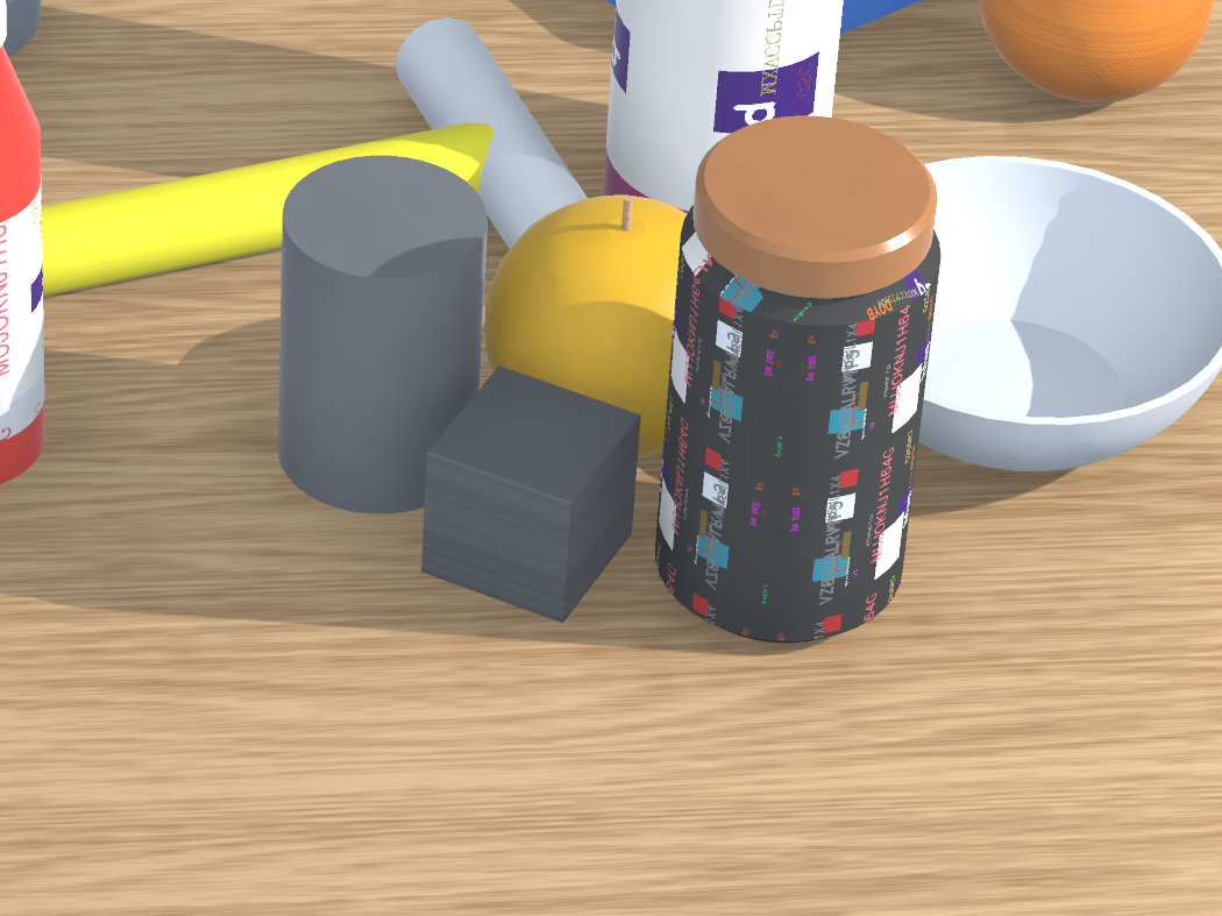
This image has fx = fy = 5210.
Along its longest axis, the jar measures 0.14 metres.
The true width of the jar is 0.07 metres.
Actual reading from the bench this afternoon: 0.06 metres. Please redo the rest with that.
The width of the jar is 0.06 metres.
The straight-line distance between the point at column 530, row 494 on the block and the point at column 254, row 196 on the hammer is 0.15 metres.
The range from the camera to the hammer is 1.35 metres.
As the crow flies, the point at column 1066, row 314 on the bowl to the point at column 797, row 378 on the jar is 0.17 metres.
